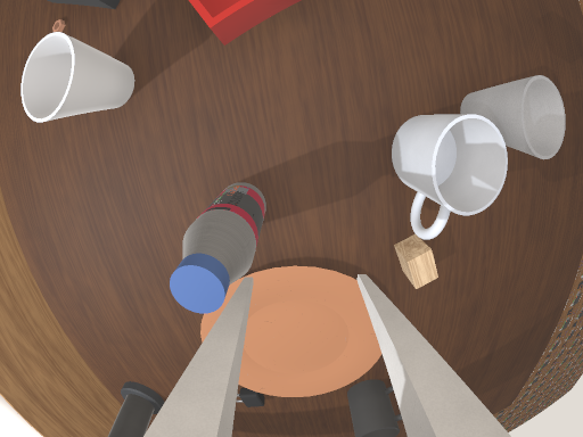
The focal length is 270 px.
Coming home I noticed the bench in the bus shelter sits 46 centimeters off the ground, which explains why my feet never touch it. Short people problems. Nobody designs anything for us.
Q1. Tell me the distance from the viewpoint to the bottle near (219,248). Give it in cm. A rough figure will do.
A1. The bottle near (219,248) sits about 14 centimeters away.

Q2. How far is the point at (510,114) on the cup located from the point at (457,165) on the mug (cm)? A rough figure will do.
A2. They're about 10 centimeters apart.

